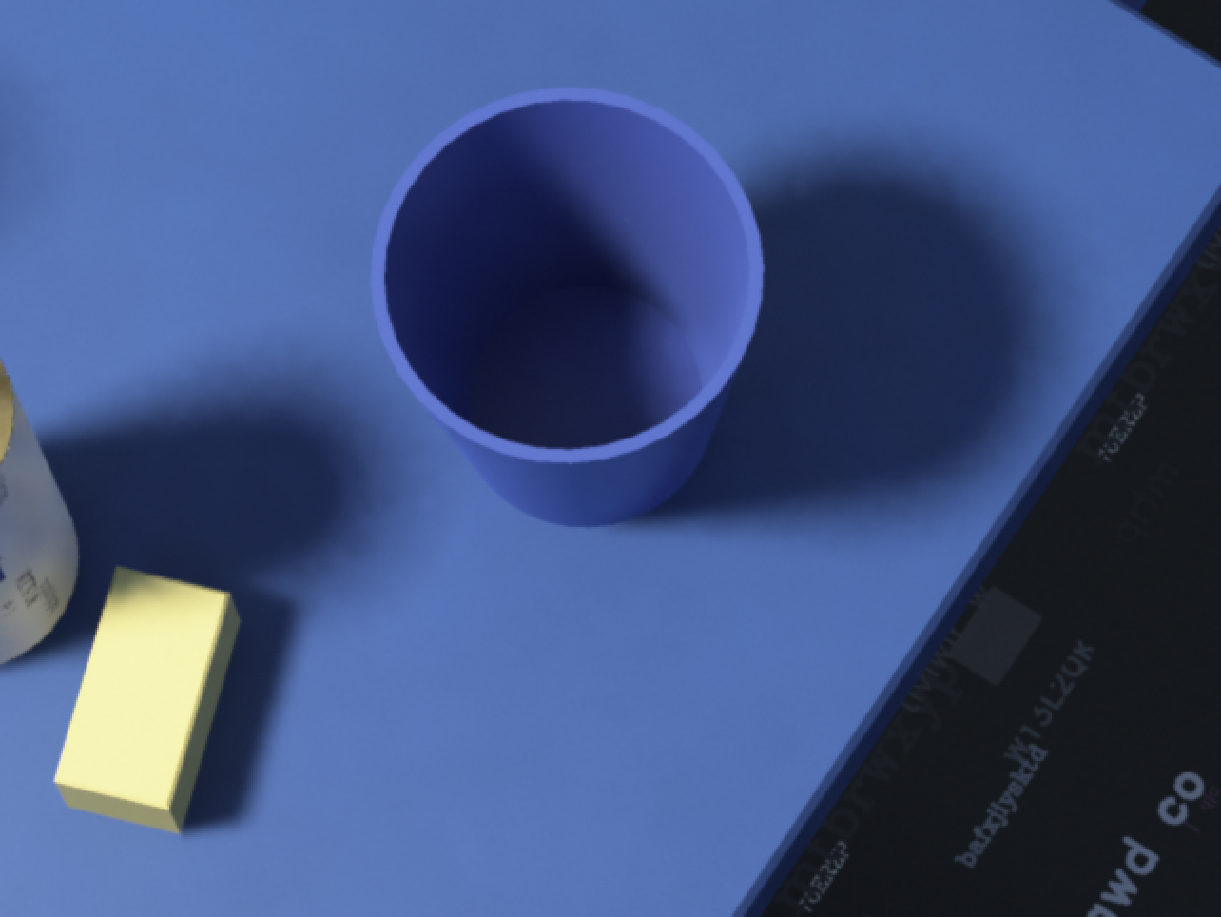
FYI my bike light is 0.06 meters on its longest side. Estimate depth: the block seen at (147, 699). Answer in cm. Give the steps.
Real size ~ 5.6 cm
Edges: (114, 817), (180, 582)
Apparent size = sqrt((180 - 114)**2 + (817 - 582)**2) = 244 px
Focal length ~ 6830 px
Depth = focal length * real size / apparent size = 6830 * 5.6 / 244 = 156.8 cm
